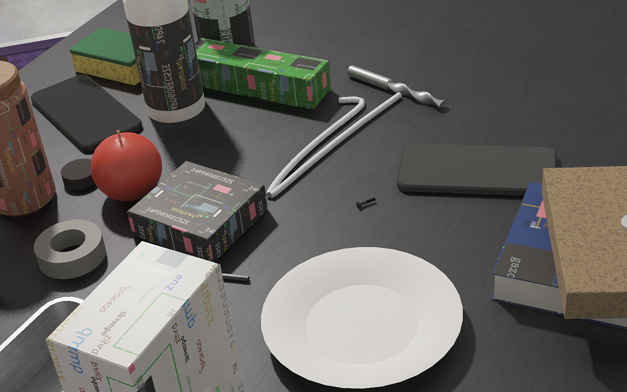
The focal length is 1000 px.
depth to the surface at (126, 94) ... 44.8 in
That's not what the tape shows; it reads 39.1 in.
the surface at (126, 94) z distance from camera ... 39.1 in
